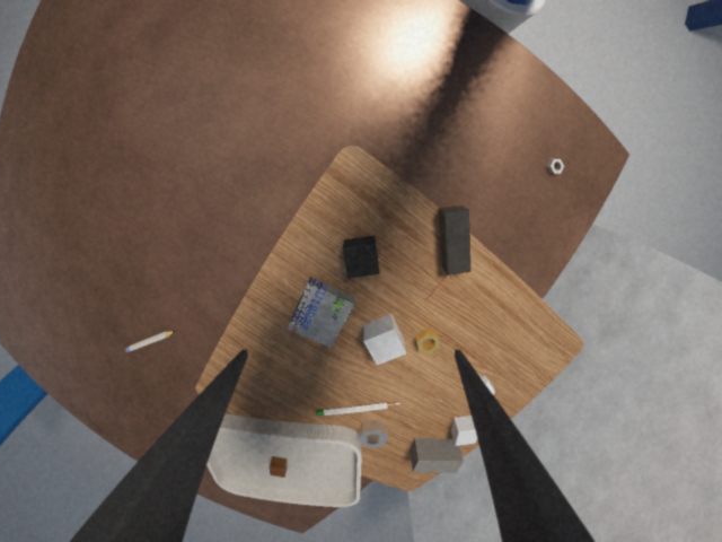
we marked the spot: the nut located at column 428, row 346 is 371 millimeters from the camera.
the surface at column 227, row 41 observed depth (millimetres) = 256
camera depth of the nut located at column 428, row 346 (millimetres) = 371
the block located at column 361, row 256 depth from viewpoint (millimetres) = 304
